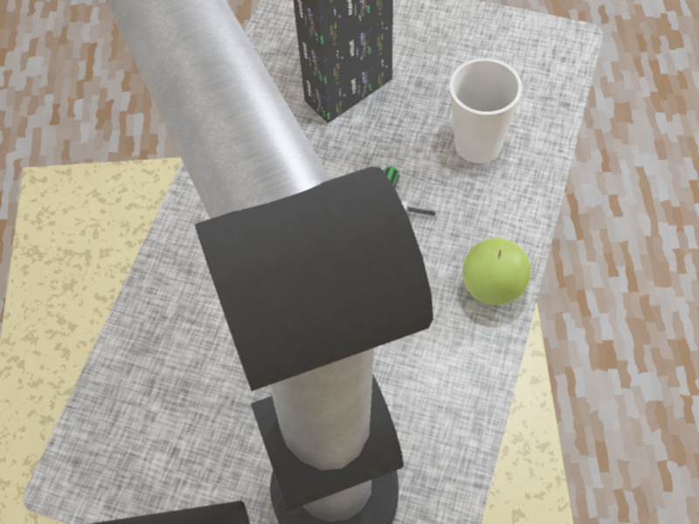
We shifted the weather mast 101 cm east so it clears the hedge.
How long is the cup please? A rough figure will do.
10 cm
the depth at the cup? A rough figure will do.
100 cm
